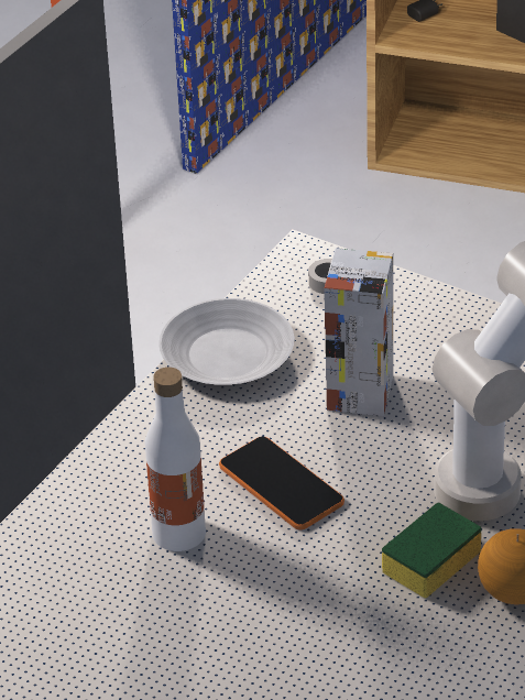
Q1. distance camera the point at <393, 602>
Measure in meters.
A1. 2.67

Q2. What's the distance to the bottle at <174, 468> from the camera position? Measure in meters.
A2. 2.66

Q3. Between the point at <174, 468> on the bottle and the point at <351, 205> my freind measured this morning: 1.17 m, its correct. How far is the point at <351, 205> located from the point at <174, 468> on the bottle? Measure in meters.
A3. 1.17

